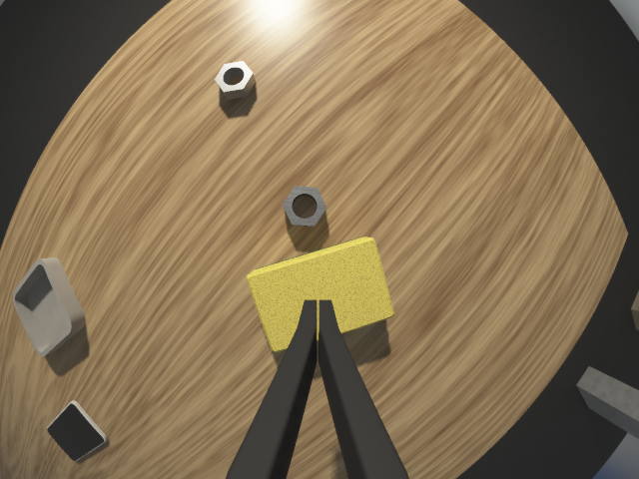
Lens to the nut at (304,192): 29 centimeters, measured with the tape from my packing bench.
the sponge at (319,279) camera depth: 27 centimeters
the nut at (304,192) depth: 29 centimeters
